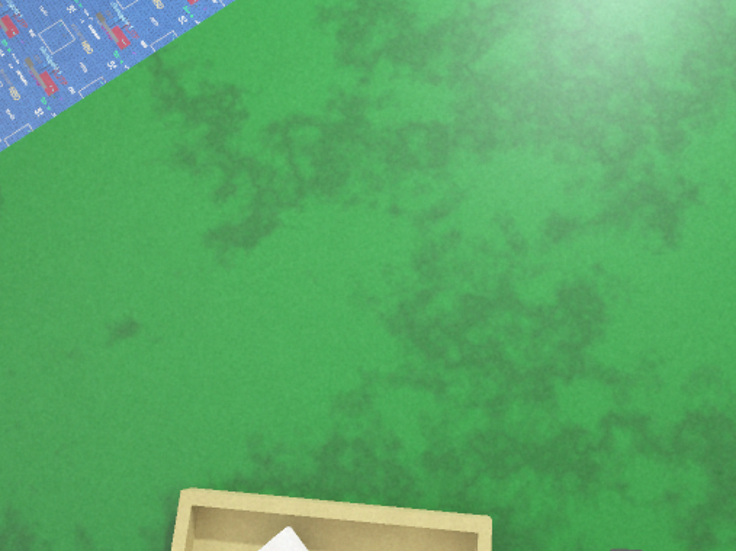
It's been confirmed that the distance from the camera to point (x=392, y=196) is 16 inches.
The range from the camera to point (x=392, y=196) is 16 inches.
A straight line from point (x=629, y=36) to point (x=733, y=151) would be 4 inches long.
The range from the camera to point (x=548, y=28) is 17 inches.
